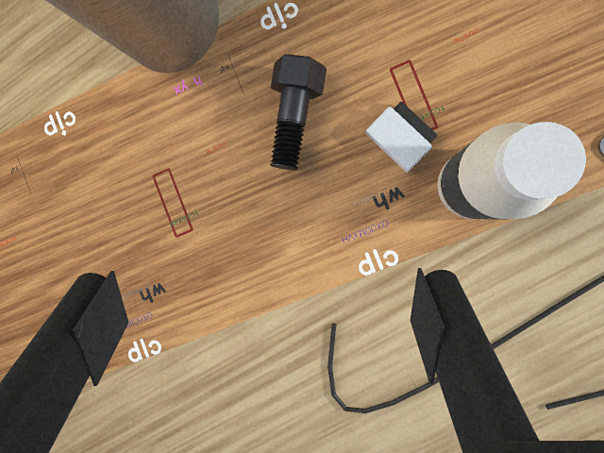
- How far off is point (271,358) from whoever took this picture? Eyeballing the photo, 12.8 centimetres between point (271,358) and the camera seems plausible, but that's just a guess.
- about 31.2 centimetres
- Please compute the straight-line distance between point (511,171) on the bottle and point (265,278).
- about 18.8 centimetres
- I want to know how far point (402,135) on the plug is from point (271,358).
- about 18 centimetres
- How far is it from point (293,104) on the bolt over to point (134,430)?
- about 27 centimetres
